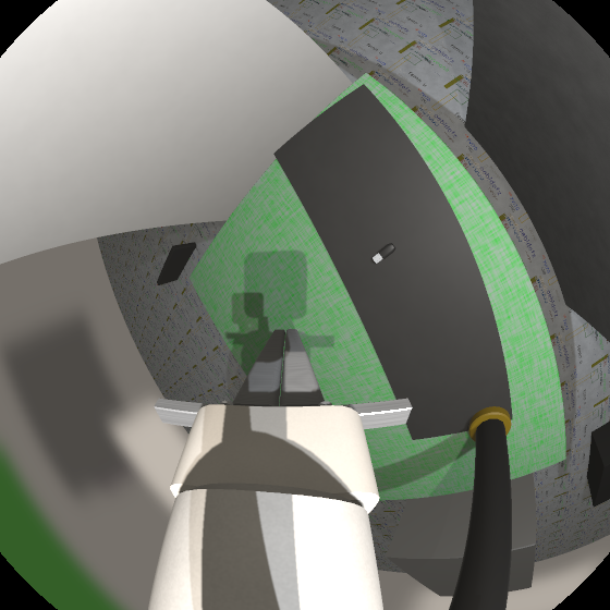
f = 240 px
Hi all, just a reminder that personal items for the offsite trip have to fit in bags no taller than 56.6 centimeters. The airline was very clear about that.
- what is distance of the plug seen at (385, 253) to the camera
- approx. 37 centimeters
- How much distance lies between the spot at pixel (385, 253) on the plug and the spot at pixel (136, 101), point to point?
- approx. 56.6 centimeters
